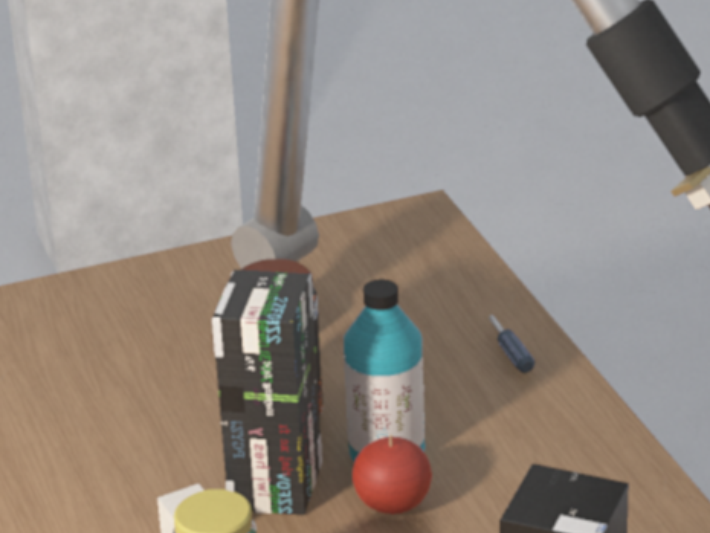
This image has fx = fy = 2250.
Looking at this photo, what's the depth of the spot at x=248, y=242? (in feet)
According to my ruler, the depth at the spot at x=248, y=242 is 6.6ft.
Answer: 6.6ft.
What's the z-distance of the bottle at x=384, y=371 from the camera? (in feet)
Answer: 6ft.
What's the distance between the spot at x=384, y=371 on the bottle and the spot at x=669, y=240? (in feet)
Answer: 5.7ft.
